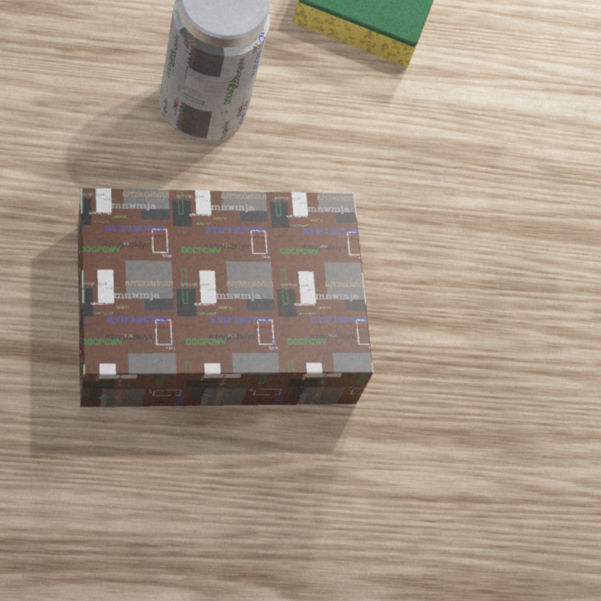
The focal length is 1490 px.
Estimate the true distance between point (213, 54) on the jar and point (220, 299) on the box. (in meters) ~0.188 meters
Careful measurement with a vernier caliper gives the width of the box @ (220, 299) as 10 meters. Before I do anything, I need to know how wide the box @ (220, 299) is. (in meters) That 10 meters doesn't fit this picture. I'd estimate 0.216 meters.
